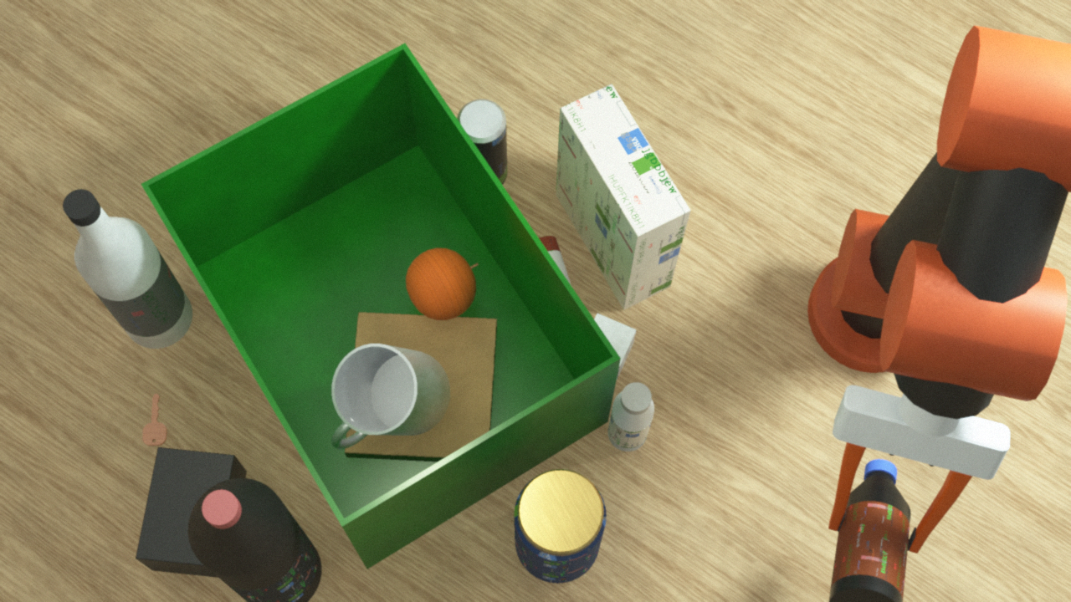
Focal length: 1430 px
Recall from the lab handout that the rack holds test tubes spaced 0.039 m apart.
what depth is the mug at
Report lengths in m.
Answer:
The z-distance from the camera to the mug is 1.52 m.
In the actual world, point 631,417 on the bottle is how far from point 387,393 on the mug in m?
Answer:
Taking depth into account, point 631,417 on the bottle and point 387,393 on the mug are 0.27 m apart.
